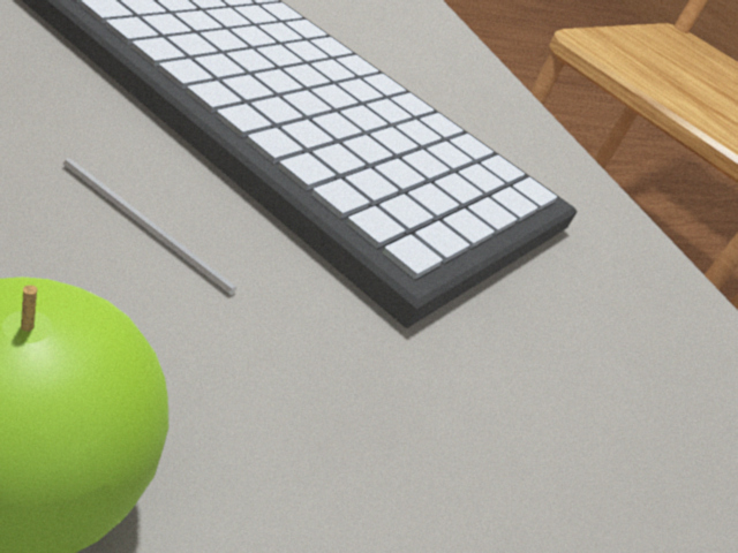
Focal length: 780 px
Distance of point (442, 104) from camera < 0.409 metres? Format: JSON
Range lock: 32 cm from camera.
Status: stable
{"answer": true}
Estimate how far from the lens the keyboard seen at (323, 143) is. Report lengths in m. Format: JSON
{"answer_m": 0.241}
